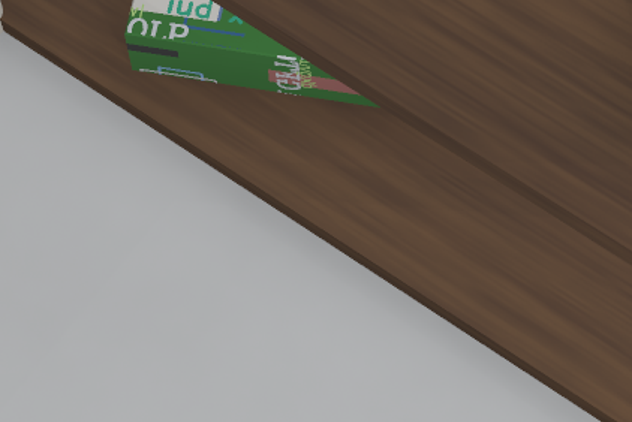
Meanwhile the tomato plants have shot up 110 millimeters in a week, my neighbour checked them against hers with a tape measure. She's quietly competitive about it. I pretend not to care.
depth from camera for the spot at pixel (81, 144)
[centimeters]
111.7
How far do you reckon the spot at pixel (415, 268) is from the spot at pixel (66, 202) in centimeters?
17.1
